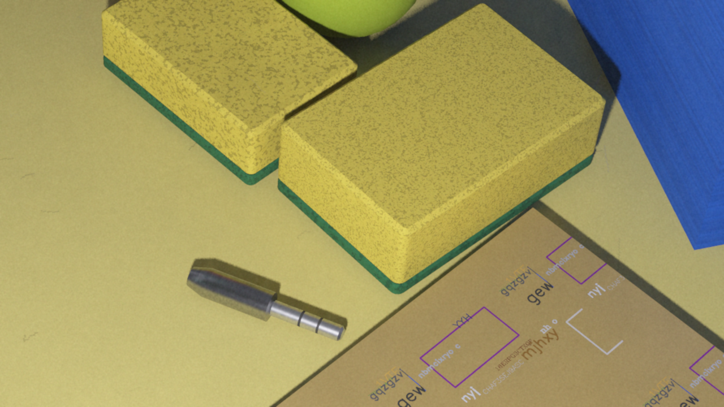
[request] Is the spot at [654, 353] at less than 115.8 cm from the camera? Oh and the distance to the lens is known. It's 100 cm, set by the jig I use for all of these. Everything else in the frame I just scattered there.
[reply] Yes
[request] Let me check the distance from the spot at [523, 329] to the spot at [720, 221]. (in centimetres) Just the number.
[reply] 12.9
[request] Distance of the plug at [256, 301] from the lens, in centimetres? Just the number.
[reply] 100.1
